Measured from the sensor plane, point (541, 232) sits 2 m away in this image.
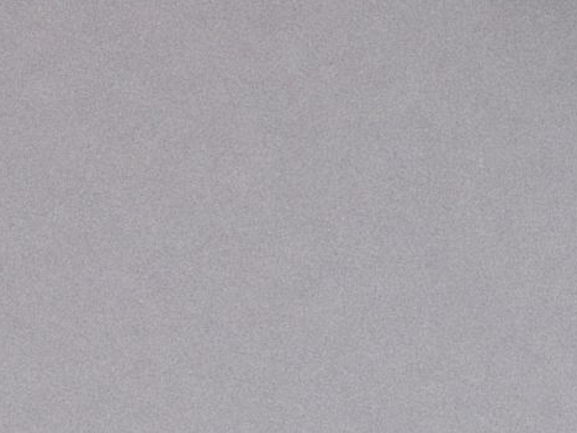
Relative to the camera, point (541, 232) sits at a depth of 2 m.
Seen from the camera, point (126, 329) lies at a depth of 1.94 m.
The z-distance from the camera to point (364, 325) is 1.95 m.
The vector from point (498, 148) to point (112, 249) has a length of 0.18 m.
